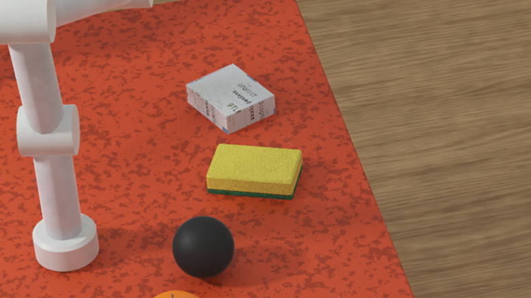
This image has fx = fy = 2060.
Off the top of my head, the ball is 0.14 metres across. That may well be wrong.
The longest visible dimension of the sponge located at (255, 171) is 0.1 metres.
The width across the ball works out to 0.07 metres.
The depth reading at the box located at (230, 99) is 2.42 metres.
